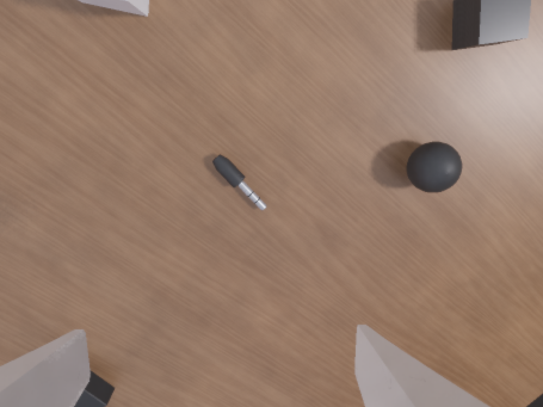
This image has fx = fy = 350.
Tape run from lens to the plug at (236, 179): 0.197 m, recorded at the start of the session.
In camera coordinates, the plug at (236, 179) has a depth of 0.197 m.
